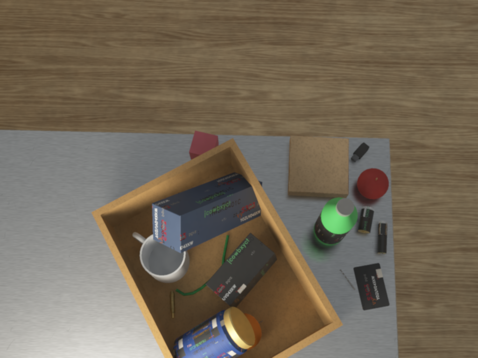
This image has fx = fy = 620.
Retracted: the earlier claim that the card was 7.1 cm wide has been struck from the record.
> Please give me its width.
5.4 cm or so.
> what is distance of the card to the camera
Depth: 122.5 cm.
